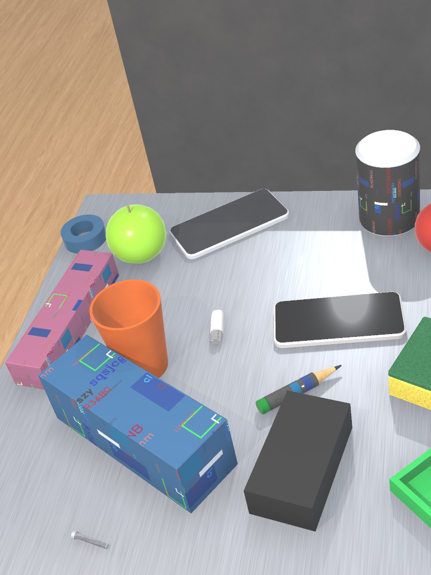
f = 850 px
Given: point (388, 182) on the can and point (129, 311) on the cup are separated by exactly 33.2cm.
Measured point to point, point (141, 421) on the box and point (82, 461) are 10.6cm apart.
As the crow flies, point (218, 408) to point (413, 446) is 20.1cm.
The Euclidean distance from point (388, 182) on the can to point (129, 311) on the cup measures 33.2cm.
